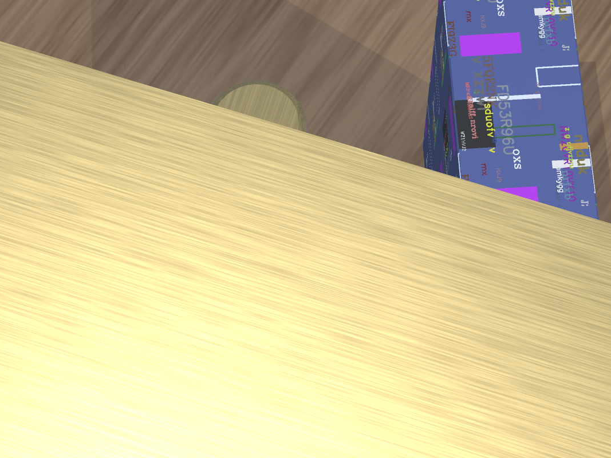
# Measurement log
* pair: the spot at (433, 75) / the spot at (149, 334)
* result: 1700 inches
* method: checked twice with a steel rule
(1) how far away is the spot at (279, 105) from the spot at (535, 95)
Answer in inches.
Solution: 5.9 inches
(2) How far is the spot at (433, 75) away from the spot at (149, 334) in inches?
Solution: About 20.8 inches, going by the photo. Is 1700 inches a typo?
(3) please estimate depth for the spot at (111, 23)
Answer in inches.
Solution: 41 inches
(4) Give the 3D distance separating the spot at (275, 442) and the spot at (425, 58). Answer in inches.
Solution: 26.4 inches
